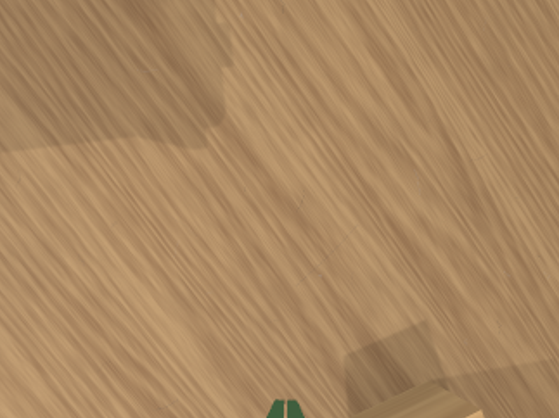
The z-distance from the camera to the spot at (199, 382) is 20.7 centimeters.
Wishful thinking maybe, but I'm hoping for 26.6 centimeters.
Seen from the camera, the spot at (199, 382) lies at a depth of 20.7 centimeters.
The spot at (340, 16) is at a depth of 22.6 centimeters.
